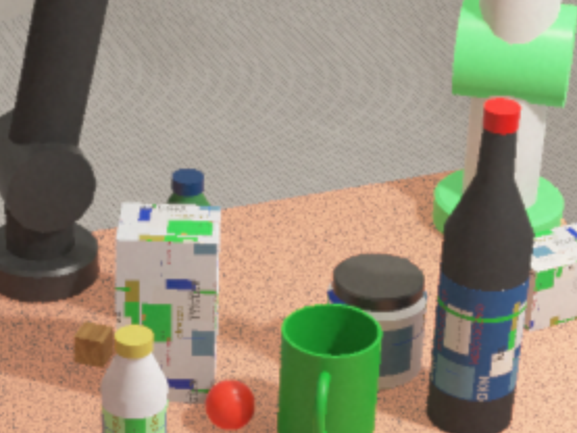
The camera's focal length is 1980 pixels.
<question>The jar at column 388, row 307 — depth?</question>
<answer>1.73 m.</answer>
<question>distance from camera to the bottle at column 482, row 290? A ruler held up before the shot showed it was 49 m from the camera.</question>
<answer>About 1.64 m, going by the photo. Is 49 m a typo?</answer>
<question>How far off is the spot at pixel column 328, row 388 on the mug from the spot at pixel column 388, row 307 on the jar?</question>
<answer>0.13 m.</answer>
